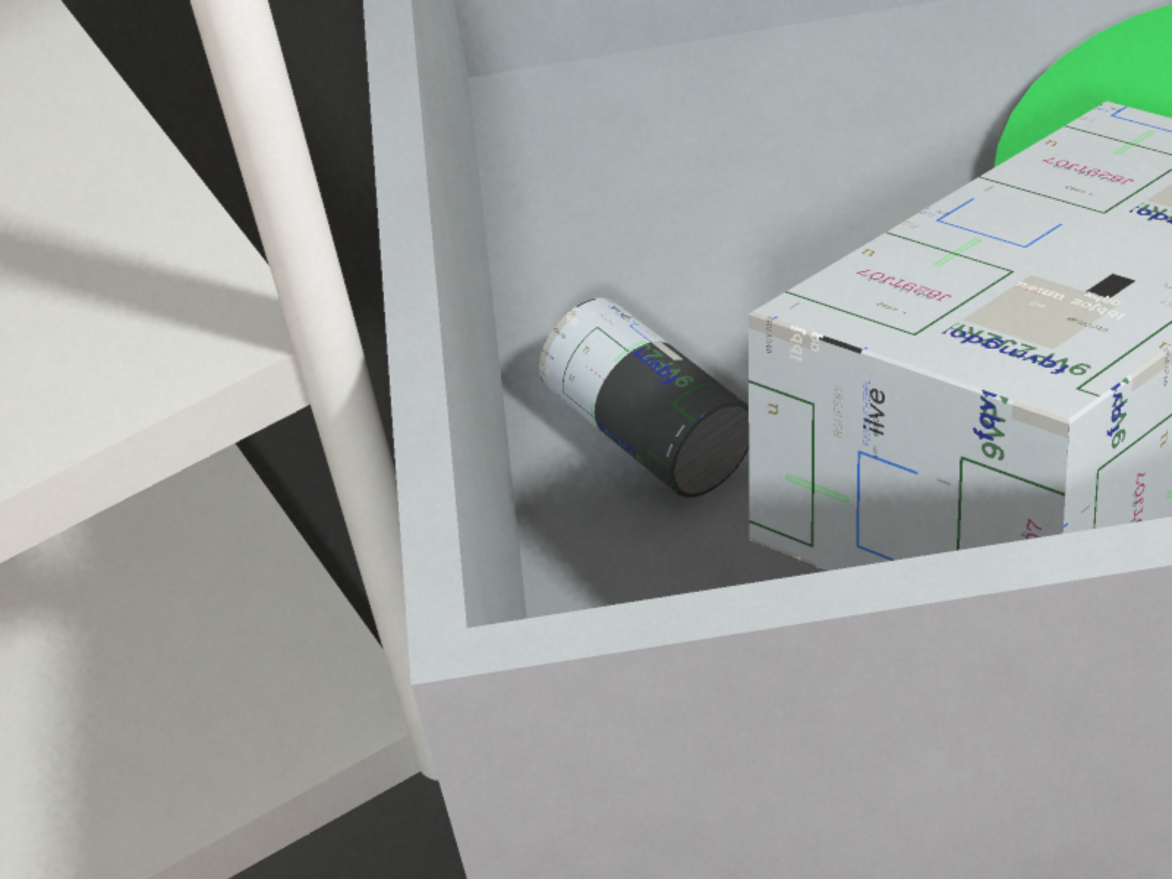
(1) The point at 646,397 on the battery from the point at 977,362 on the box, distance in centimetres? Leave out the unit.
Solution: 16.2
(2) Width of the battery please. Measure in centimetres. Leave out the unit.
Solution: 3.2
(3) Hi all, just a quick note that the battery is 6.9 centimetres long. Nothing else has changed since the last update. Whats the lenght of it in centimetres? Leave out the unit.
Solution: 6.9
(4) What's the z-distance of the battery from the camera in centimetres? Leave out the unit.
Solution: 80.9
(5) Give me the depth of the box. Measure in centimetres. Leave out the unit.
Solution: 66.5
